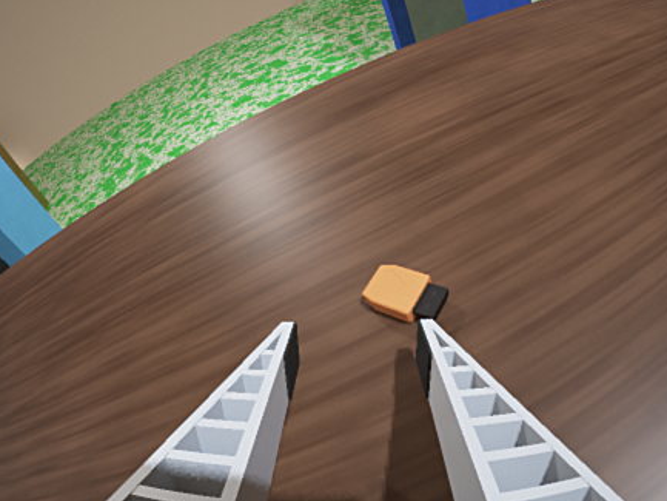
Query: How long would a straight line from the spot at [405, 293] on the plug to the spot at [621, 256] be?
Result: 9 centimetres.
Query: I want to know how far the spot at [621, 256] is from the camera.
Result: 13.8 centimetres.
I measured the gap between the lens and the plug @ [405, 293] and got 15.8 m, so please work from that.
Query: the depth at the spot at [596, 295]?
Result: 13.3 centimetres.
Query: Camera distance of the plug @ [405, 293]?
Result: I think there's been a mix-up: it looks like 15.8 centimetres, not 15.8 m.
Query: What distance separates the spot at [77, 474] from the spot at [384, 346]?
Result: 16.6 centimetres.
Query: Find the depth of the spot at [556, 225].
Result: 15.9 centimetres.
